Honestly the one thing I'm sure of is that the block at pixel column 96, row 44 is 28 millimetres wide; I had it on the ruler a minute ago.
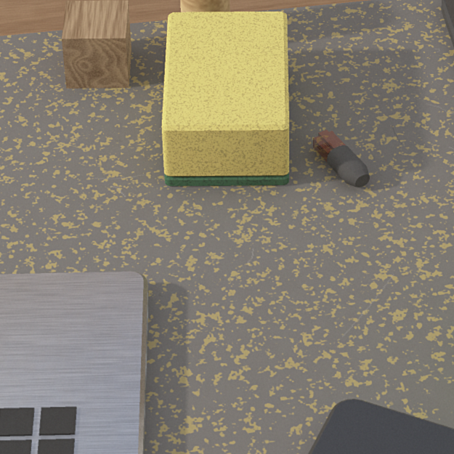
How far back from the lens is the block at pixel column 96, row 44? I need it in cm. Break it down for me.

Physical size ≈ 2.8 cm, as given
Endpoints: (62, 44), (131, 43)
Apparent size = √((131 − 62)² + (44 − 43)²) = 69 px
Focal length ≈ 1950 px
Distance = focal length × physical size ÷ apparent size = 1950 × 2.8 ÷ 69 = 79.1 cm
